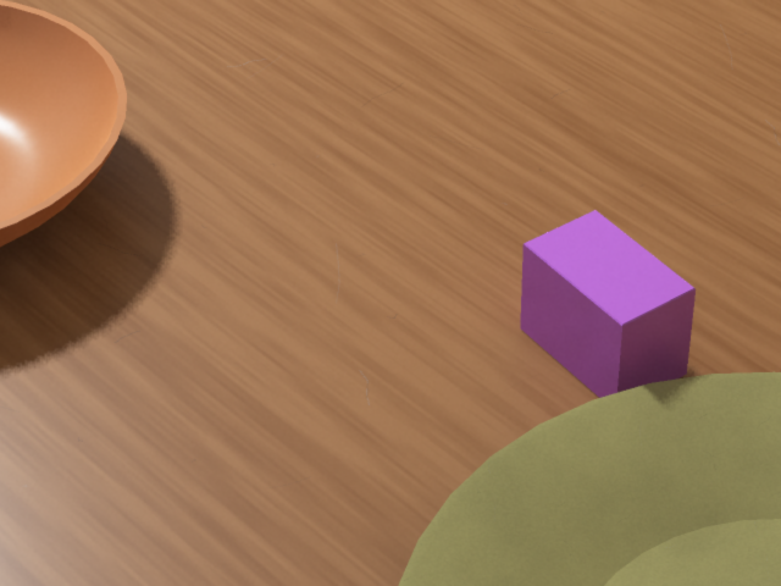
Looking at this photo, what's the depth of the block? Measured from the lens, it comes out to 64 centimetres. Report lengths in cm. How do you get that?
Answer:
Distance ~ 64.0 cm (your figure)
There's nothing to calculate: the depth is 64.0 cm.
